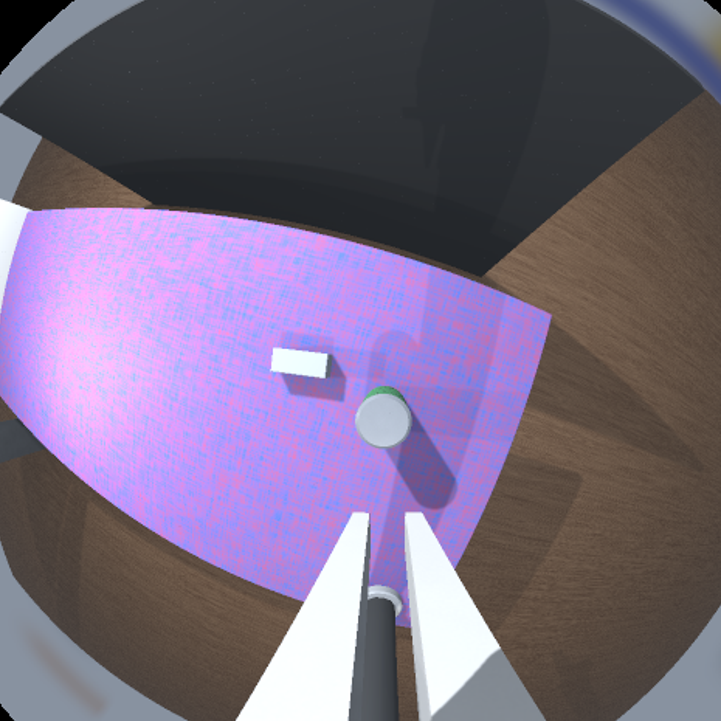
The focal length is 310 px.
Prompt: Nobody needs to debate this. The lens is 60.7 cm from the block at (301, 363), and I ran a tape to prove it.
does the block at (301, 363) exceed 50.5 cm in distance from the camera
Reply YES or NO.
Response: YES

